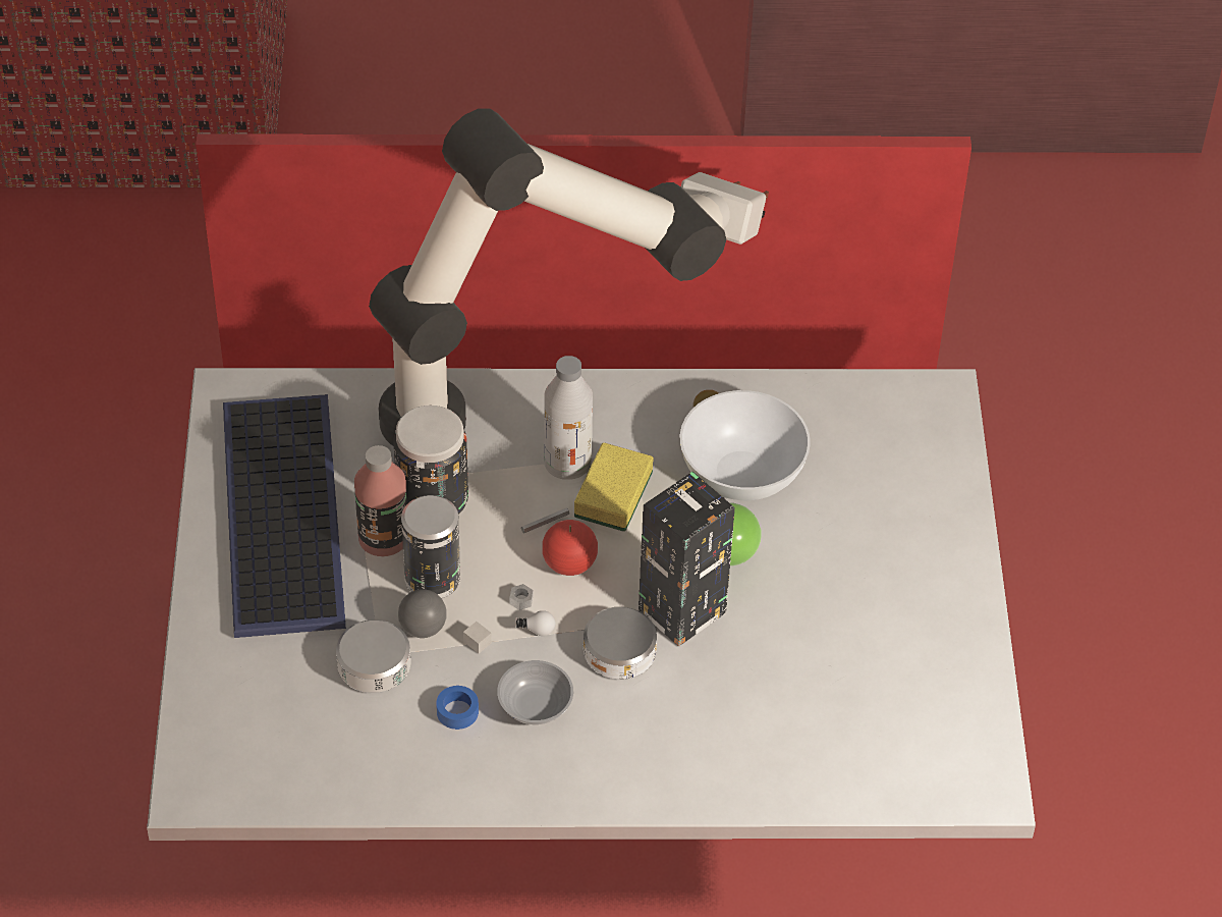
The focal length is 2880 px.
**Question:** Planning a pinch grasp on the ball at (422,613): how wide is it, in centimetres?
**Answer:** Approximately 6 cm.

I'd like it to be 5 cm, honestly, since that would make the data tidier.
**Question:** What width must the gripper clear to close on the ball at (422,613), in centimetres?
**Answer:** 6 cm, roughly.

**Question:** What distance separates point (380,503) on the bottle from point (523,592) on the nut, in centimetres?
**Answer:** Roughly 20 cm in a straight line.

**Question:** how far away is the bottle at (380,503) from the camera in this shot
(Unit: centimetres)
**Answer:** Approximately 337 cm.

